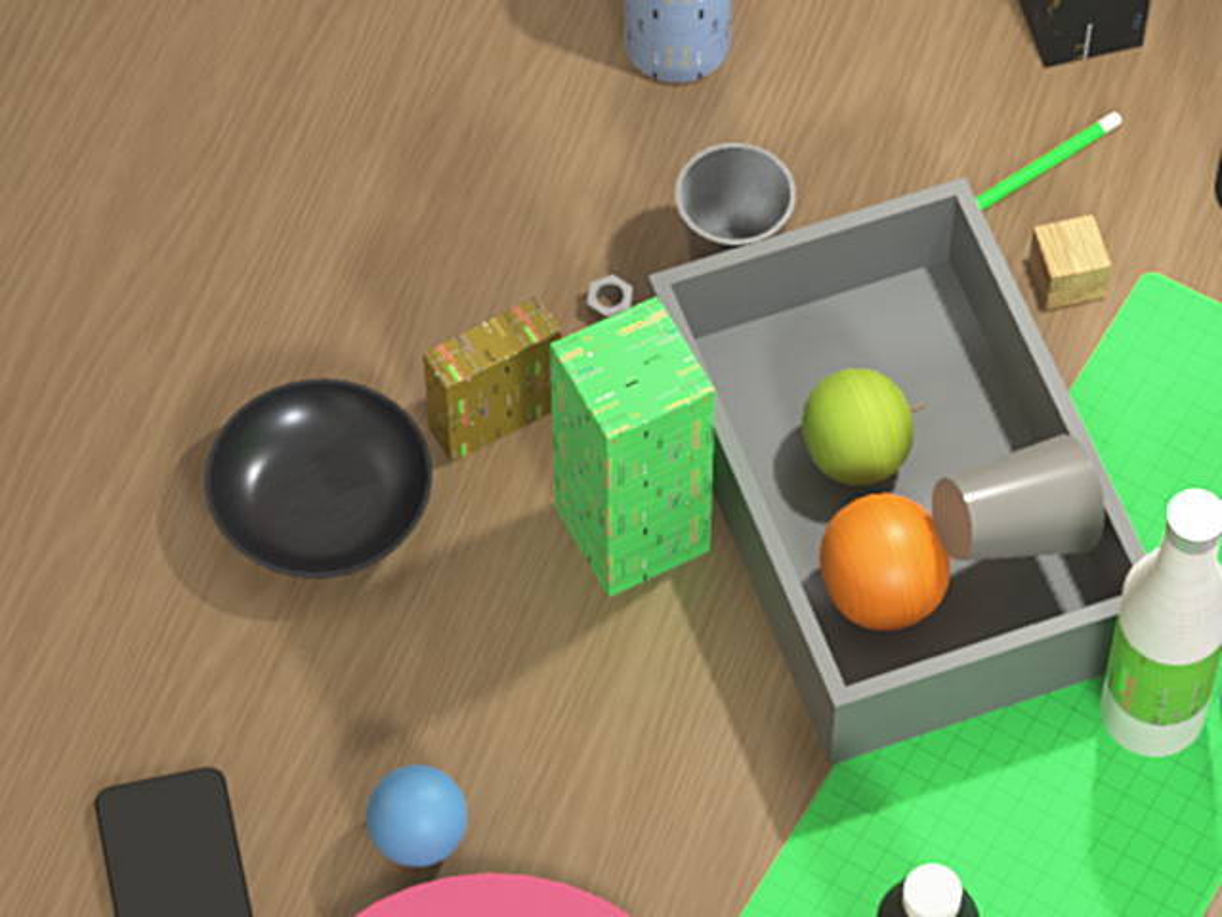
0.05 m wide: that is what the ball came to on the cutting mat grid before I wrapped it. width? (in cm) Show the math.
Actual span = 5.0 cm (from the question)
No estimate is needed, so the answer is 5.0 cm.
